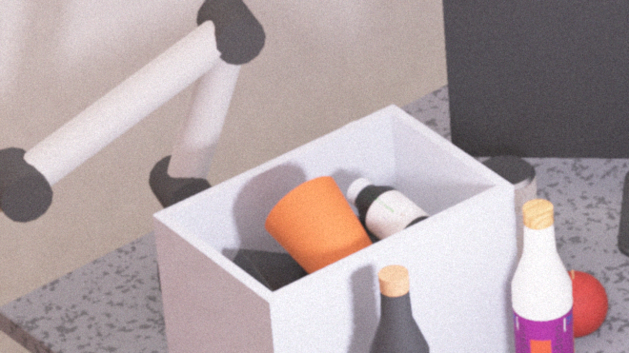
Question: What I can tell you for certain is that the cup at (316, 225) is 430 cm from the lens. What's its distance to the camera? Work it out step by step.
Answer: Distance from the camera ≈ 430.0 cm, as given
No estimate is needed, so the answer is 430.0 cm.
